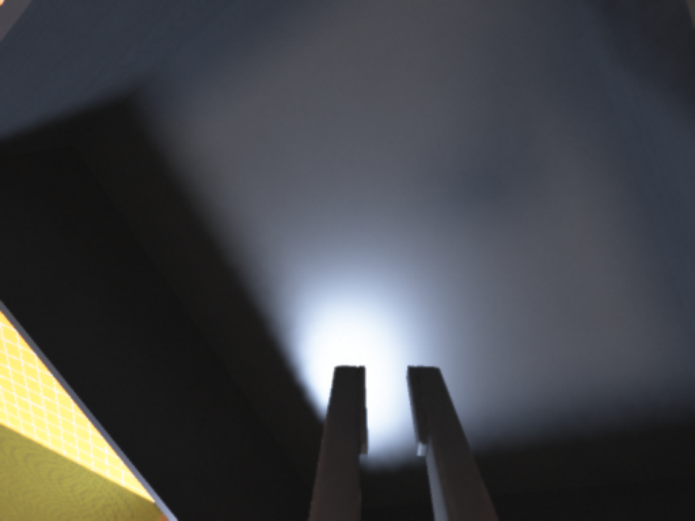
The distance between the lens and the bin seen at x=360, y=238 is 8 inches.
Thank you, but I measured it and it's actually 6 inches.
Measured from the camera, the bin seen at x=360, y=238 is 6 inches away.
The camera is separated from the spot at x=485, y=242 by 5 inches.
